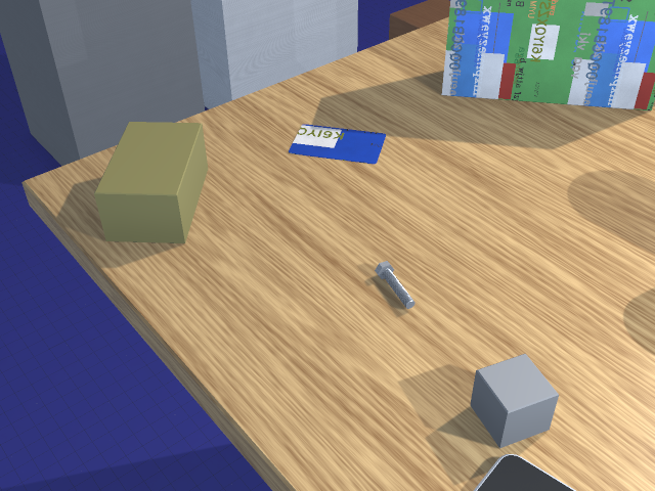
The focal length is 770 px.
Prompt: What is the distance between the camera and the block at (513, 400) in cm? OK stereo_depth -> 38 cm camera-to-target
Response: 38

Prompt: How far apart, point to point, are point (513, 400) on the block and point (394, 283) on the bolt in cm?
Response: 12

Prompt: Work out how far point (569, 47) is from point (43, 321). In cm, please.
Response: 123

